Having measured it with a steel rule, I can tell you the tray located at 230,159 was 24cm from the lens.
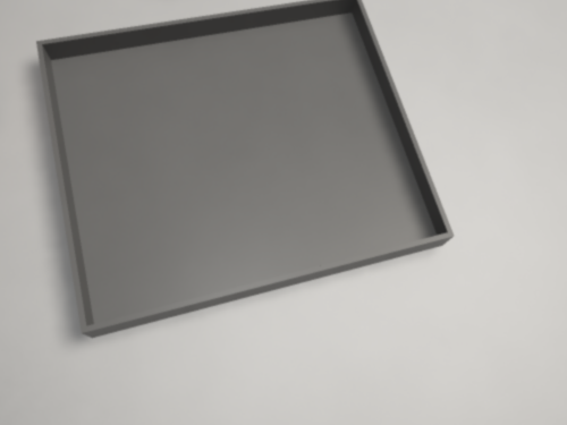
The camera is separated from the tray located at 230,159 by 24cm.
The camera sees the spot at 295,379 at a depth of 21cm.
